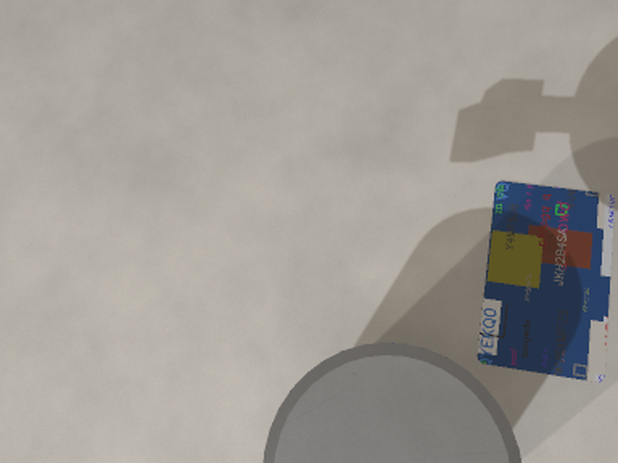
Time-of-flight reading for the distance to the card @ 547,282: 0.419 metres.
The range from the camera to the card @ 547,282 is 0.419 metres.
